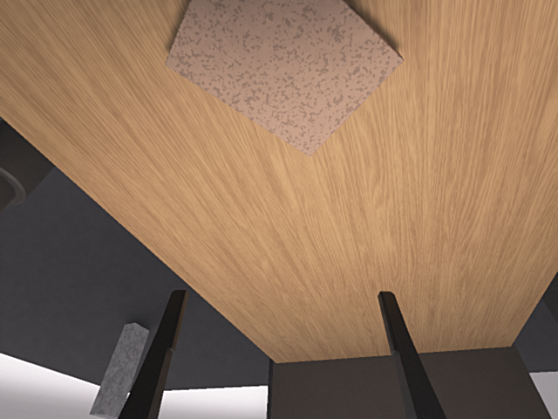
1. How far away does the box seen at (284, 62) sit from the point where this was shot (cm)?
26.4cm
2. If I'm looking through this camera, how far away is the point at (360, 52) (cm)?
25.6cm
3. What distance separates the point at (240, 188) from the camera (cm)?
41.4cm
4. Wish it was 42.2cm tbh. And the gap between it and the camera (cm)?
41.4cm
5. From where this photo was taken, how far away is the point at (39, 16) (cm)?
26.7cm
